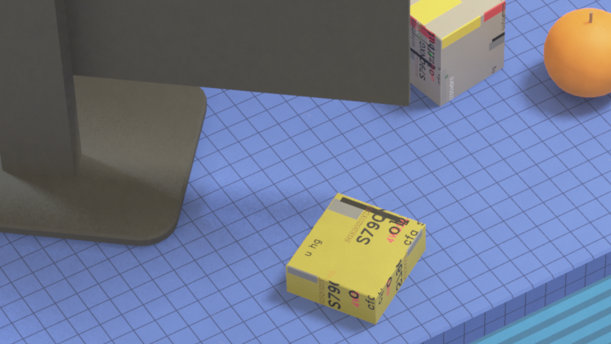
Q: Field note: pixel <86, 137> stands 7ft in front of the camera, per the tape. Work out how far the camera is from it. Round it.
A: 7ft
